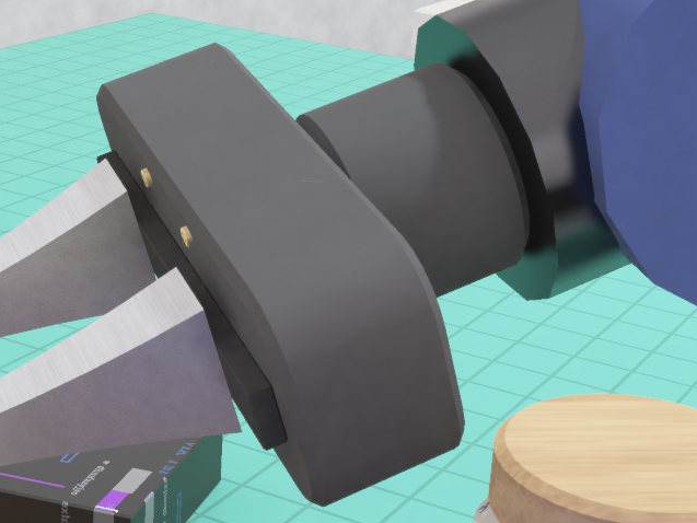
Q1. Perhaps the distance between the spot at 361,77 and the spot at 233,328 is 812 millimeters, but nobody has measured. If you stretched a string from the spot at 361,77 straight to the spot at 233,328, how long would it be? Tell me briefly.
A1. 897 millimeters or so.

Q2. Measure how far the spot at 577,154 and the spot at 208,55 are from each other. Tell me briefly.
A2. Straight line: 113 millimeters.

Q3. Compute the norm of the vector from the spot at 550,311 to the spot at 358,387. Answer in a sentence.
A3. My estimate is 471 millimeters.

